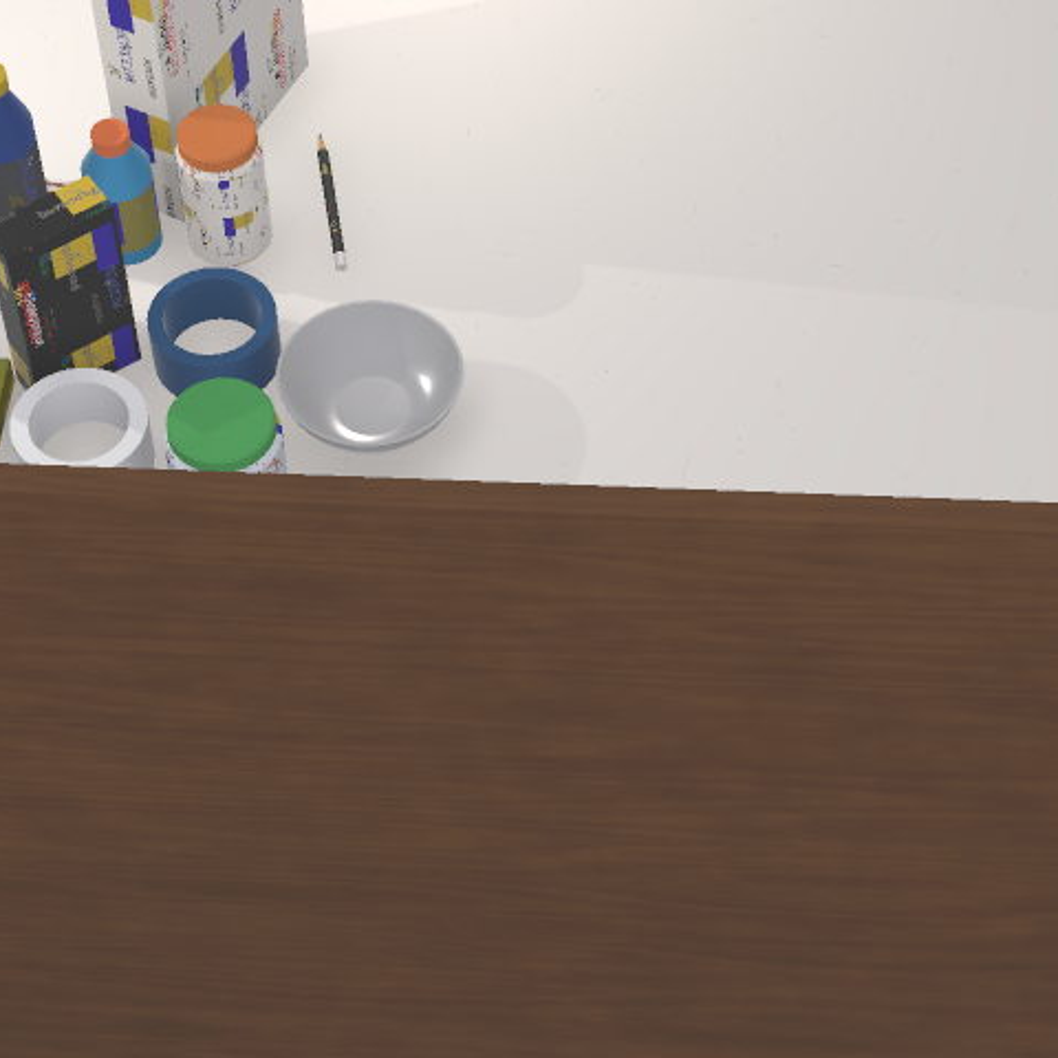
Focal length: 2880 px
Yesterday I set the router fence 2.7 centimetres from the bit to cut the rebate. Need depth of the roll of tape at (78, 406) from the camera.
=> The distance between the lens and the roll of tape at (78, 406) is 219 centimetres.
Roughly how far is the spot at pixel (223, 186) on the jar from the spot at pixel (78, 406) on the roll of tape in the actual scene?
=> The spot at pixel (223, 186) on the jar and the spot at pixel (78, 406) on the roll of tape are 20 centimetres apart.
